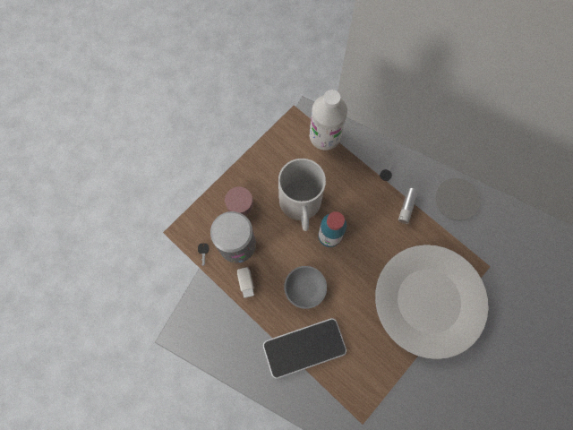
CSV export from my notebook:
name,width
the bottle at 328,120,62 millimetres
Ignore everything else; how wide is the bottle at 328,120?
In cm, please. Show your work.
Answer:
Real size = 6.2 cm, as given
No estimate is needed, so the answer is 6.2 cm.
